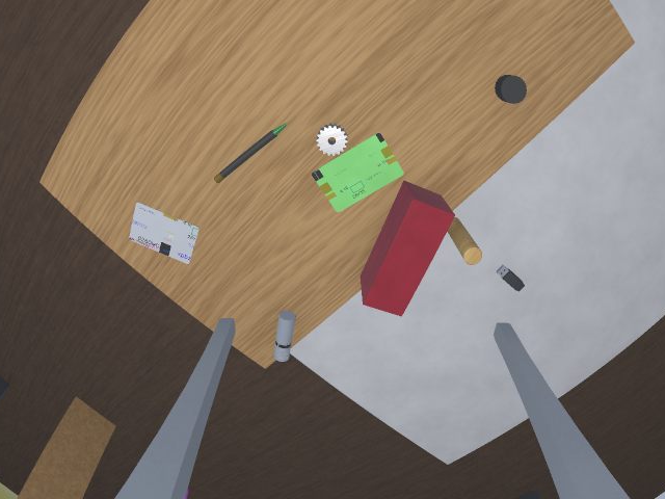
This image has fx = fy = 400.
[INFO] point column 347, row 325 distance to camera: 0.516 metres
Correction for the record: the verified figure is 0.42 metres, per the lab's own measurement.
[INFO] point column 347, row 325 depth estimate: 0.42 metres
